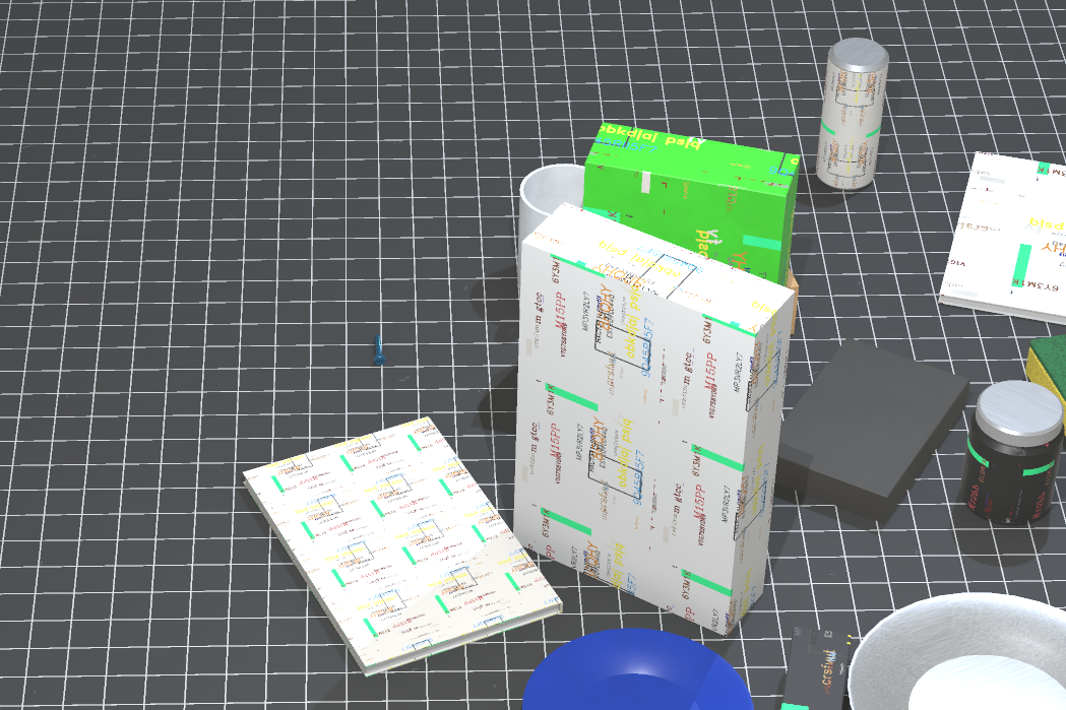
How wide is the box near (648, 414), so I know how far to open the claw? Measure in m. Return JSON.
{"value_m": 0.2}
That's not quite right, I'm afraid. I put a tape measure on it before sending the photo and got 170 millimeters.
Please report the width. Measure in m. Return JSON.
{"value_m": 0.17}
